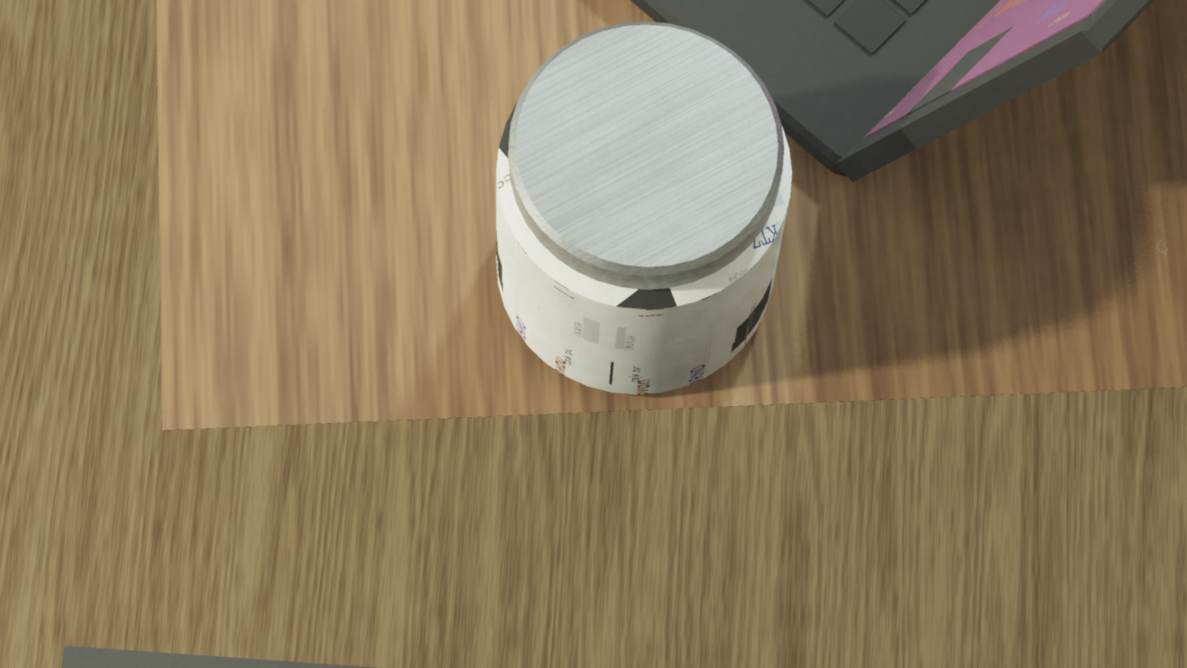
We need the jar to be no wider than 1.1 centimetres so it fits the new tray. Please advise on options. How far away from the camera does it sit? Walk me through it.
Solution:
True size ≈ 8.4 cm
Opposite edges: (497, 207), (787, 207)
Apparent size = 787 - 497 = 290 px
Focal length ≈ 3730 px
Distance from the camera = focal length · true size / apparent size = 3730 · 8.4 / 290 = 108.0 cm
